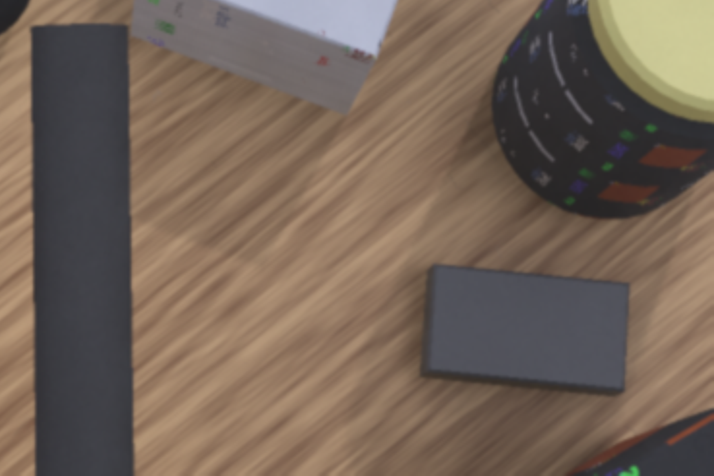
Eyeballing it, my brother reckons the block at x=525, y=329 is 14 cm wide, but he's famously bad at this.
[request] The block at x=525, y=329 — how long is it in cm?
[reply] approximately 5.4 cm
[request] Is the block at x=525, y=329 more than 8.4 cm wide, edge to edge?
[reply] no
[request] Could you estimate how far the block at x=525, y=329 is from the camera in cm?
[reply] approximately 68.2 cm
